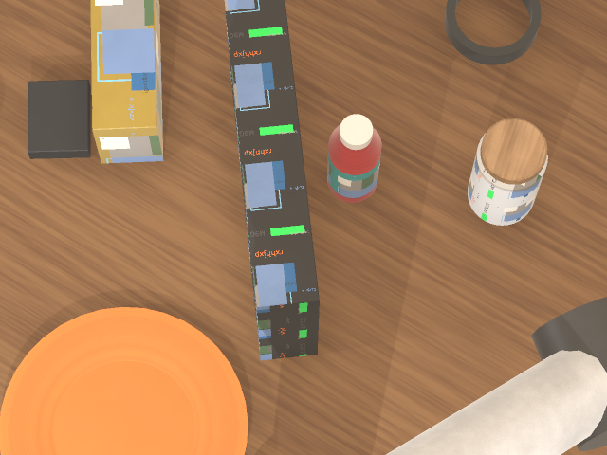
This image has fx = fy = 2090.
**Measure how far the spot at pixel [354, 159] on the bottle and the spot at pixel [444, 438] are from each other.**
about 0.4m

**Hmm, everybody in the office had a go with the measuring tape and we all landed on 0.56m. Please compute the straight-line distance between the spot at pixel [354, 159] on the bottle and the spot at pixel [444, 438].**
0.56m

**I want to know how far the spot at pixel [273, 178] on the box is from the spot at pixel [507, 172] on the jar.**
about 0.31m

